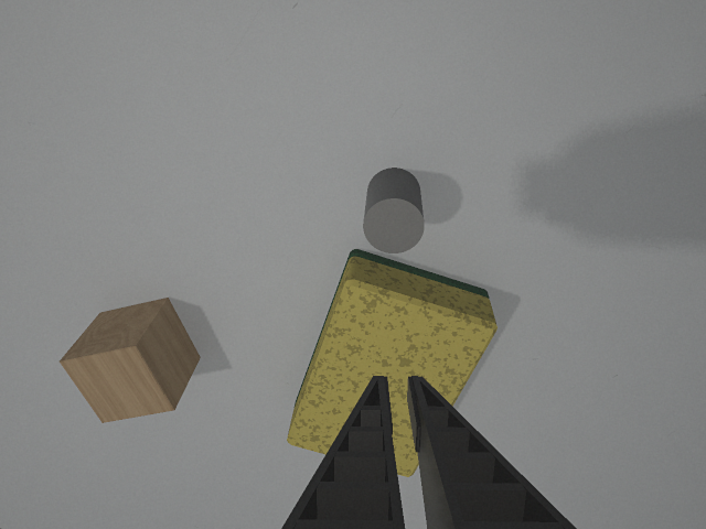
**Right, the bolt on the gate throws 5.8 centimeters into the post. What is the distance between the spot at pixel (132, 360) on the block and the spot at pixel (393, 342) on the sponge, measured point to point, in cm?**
11.5 centimeters

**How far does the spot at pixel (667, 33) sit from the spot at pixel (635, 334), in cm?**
13.6 centimeters

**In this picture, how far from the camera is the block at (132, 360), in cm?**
23.7 centimeters

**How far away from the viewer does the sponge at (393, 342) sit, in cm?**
23.4 centimeters

